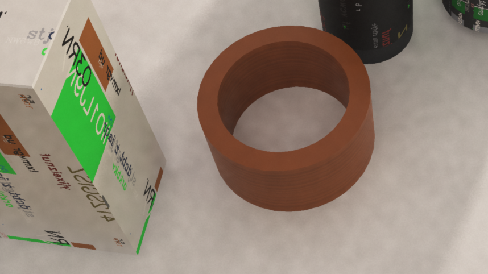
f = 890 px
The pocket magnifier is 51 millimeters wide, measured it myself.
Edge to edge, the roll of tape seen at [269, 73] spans 96 millimeters.
